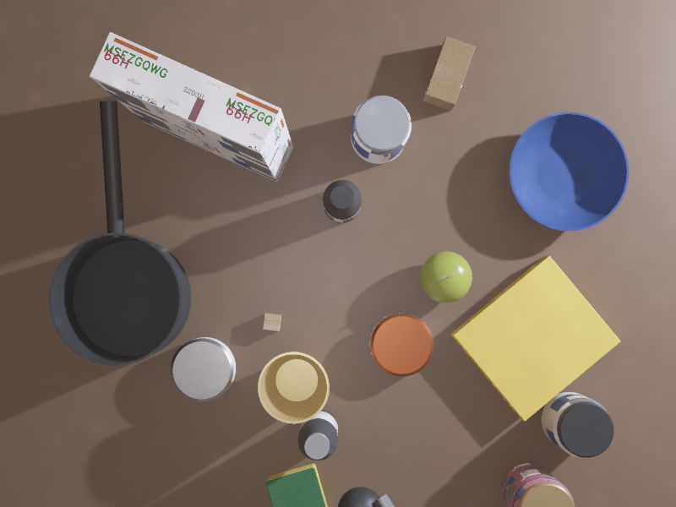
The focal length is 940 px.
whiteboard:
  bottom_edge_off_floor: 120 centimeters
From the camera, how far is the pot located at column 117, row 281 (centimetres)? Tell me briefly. It's about 129.1 centimeters away.
